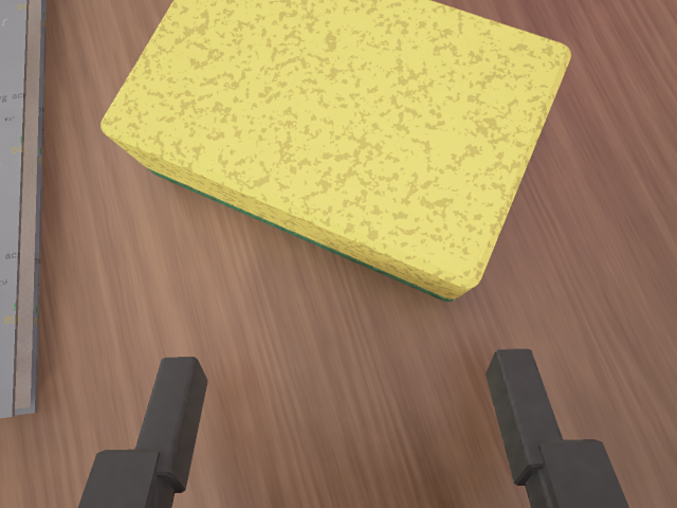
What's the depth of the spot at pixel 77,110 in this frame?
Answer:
It's roughly 17 centimetres from the lens.
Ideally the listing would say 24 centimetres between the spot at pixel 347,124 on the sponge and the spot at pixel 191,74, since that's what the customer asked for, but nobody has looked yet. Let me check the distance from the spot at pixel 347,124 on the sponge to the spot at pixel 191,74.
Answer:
My estimate is 5 centimetres.
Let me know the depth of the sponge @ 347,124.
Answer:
12 centimetres.
